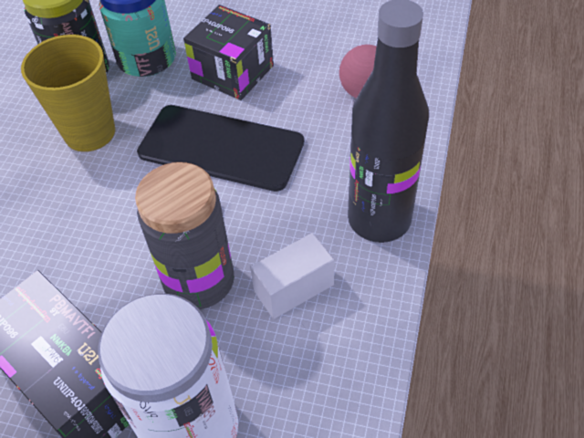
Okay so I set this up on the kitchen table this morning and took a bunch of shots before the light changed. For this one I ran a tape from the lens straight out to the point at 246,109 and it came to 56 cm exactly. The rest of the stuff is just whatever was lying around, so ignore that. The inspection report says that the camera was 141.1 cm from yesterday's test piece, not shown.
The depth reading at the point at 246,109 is 56 cm.
